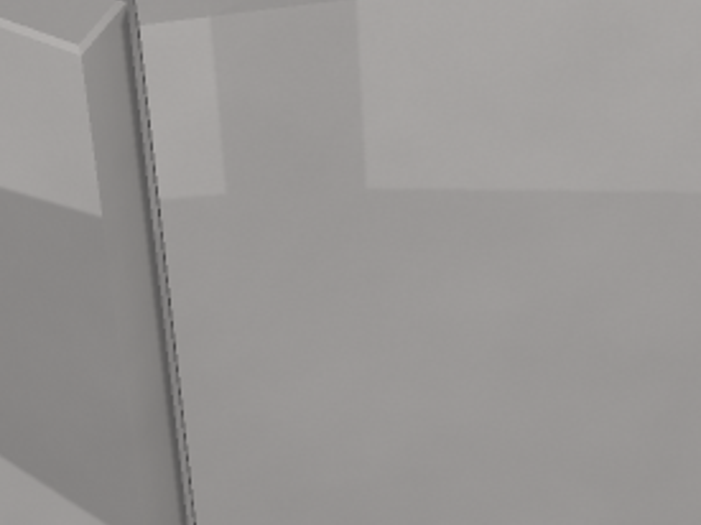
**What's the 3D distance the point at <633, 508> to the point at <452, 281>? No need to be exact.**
about 0.08 meters

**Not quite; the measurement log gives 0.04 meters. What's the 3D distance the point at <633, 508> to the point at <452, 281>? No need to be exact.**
0.04 meters

